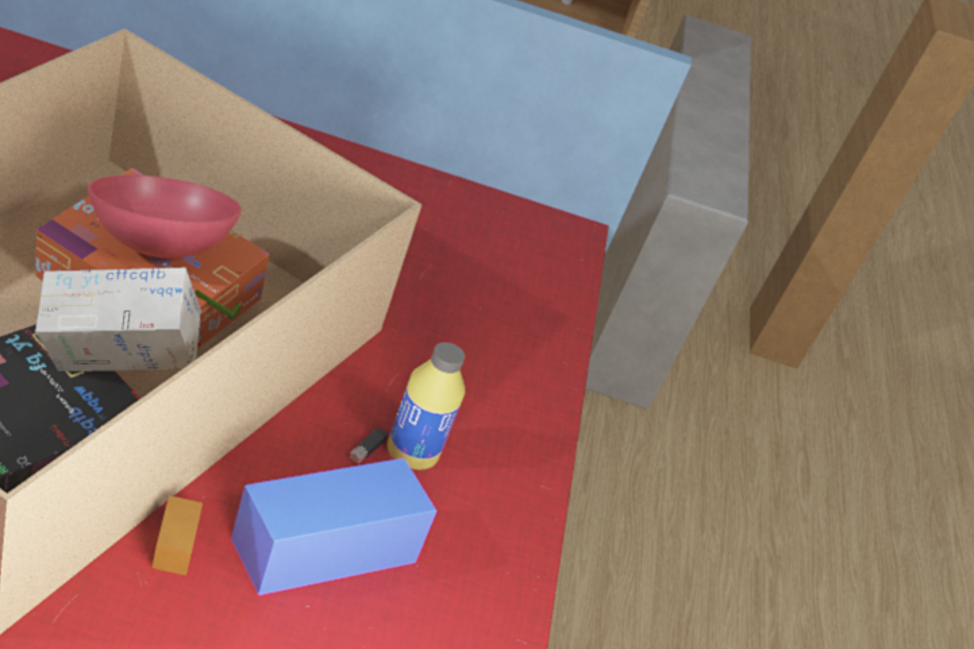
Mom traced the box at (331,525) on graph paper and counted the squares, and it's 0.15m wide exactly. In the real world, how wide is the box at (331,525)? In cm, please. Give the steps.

True size ≈ 15.0 cm, as given
So the width is 15.0 cm.
